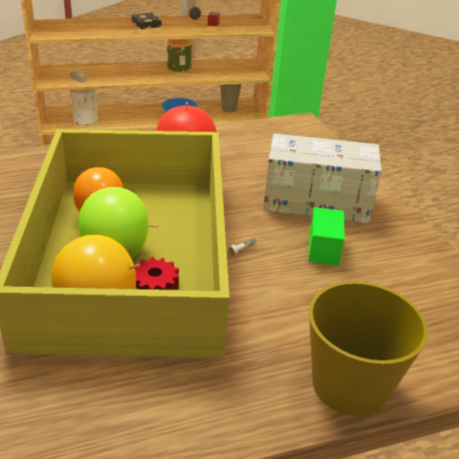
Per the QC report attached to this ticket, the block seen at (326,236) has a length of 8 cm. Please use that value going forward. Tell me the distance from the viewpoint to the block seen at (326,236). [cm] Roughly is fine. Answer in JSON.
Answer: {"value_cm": 83}
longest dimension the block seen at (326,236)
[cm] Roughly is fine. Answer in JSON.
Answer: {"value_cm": 8}
